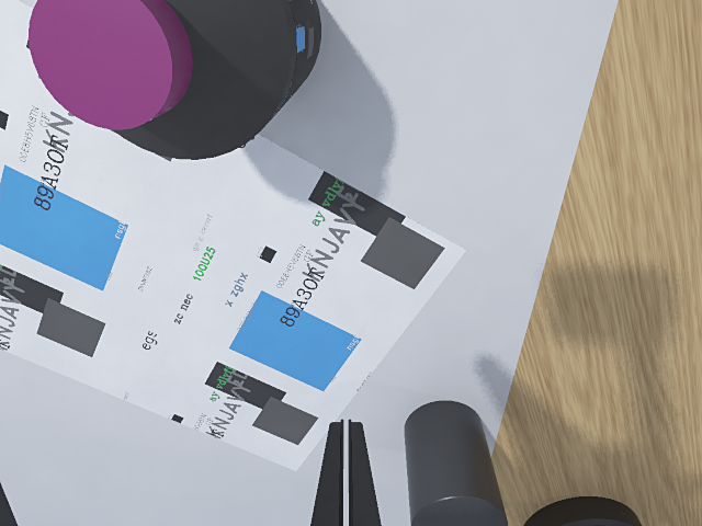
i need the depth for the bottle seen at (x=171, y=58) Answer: ~0.103 m
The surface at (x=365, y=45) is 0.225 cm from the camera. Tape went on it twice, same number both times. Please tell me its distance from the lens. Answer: About 0.225 m, going by the photo. Is 0.225 cm a typo?
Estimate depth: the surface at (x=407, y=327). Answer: ~0.296 m
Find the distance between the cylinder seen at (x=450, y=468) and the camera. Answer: ~0.275 m
